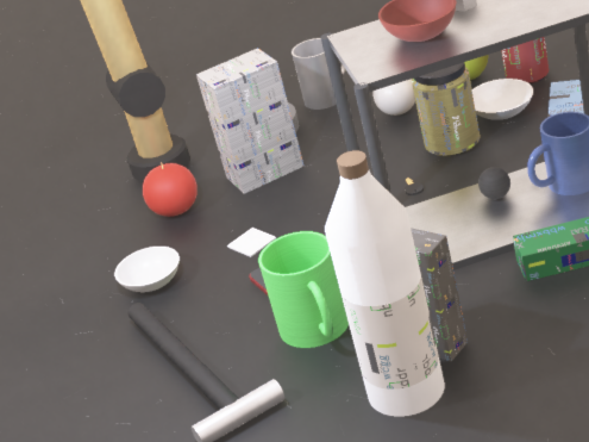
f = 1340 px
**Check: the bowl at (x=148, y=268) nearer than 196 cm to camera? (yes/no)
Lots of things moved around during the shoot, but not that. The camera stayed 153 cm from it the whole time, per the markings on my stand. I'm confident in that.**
yes

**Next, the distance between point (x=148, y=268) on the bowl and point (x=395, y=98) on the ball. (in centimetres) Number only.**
39

